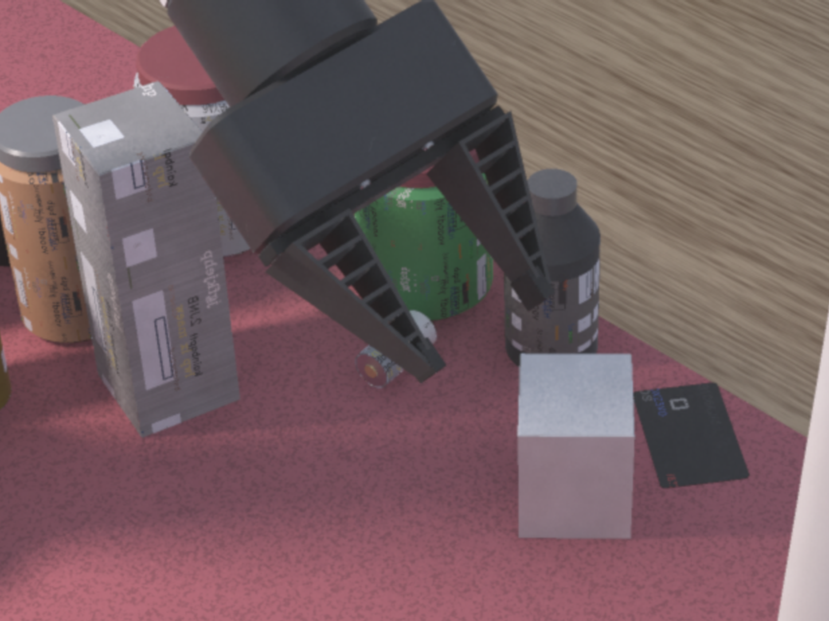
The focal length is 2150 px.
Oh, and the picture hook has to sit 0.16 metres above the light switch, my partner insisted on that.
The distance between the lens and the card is 1.3 metres.
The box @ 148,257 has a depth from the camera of 1.23 metres.
